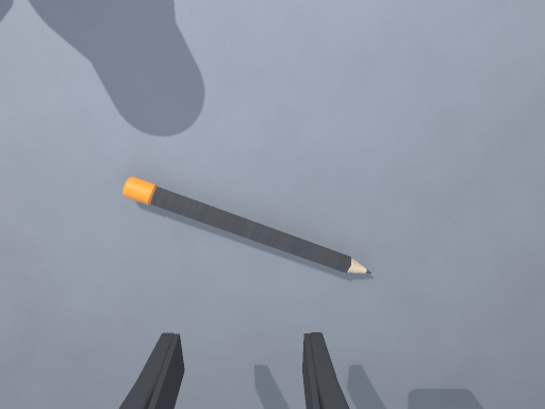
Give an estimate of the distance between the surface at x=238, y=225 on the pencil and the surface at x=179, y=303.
6.2cm
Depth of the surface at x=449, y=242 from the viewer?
16.9cm
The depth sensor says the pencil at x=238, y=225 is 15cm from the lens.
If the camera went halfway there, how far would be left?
7.5cm
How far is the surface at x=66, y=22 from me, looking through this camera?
12.4cm
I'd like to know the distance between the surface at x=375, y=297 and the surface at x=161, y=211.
11.9cm
